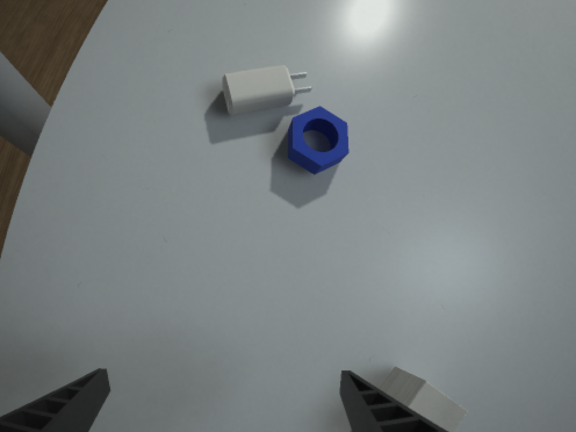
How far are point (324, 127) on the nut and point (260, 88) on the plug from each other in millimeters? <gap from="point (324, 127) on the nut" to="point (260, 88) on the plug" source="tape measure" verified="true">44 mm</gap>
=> 44 mm
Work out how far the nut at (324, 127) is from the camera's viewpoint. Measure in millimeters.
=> 212 mm
